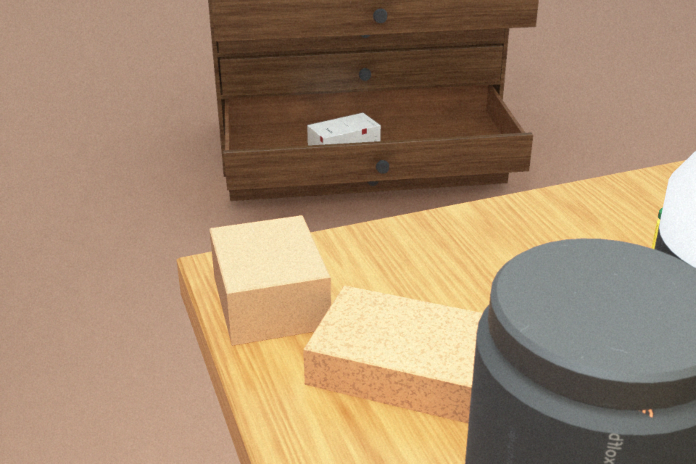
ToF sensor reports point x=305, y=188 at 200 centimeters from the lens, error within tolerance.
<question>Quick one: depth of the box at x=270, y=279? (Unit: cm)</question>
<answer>46.4</answer>
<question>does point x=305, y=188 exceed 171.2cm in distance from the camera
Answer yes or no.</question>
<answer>Yes.</answer>
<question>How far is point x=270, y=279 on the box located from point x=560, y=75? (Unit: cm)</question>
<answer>236</answer>
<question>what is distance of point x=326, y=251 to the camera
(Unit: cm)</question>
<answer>55.3</answer>
